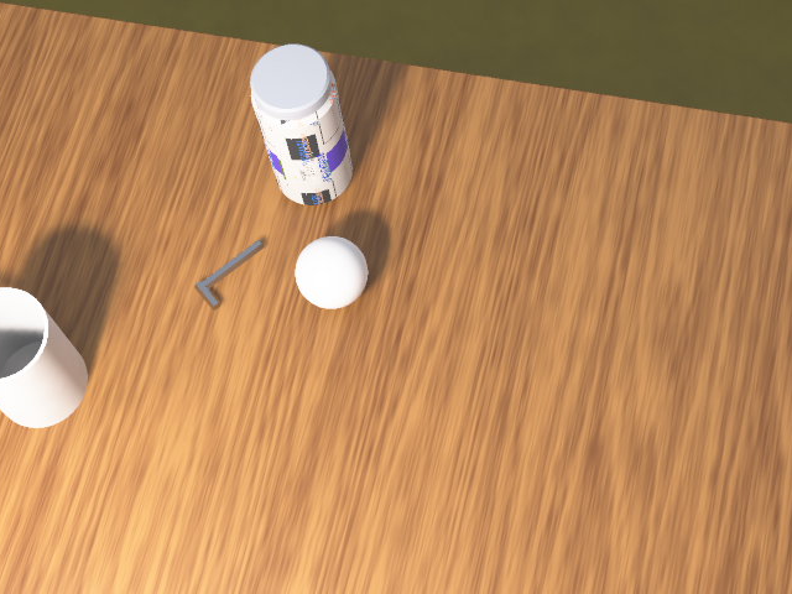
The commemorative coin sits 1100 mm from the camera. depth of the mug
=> Around 1089 mm.
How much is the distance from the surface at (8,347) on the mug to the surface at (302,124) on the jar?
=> About 301 mm.
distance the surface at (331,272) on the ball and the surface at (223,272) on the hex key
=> approx 107 mm
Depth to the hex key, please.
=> Looks like 1099 mm.
